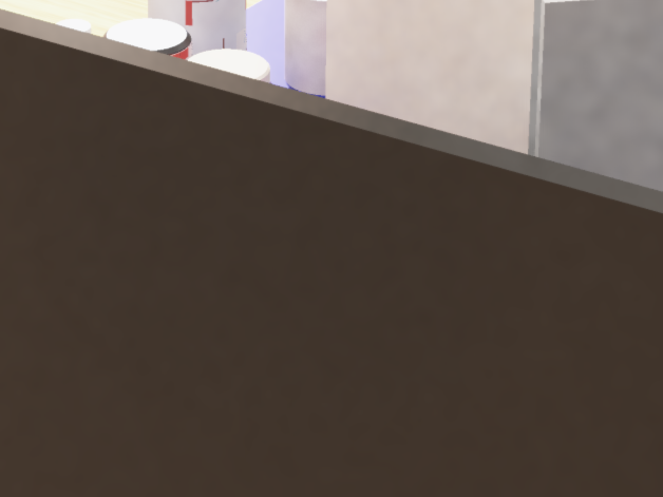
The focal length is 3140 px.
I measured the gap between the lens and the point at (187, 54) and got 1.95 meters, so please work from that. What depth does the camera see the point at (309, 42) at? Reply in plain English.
The depth of the point at (309, 42) is 2.06 meters.
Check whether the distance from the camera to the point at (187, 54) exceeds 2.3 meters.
no
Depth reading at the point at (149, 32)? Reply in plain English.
The z-distance from the camera to the point at (149, 32) is 1.96 meters.
